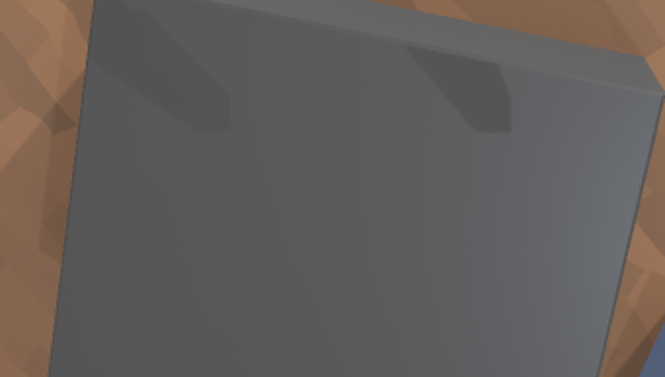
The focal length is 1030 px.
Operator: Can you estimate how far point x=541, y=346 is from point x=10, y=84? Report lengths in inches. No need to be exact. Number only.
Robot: 6
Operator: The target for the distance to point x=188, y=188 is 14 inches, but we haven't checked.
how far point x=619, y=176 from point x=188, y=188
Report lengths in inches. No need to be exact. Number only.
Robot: 4
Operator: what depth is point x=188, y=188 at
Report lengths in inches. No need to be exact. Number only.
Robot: 9
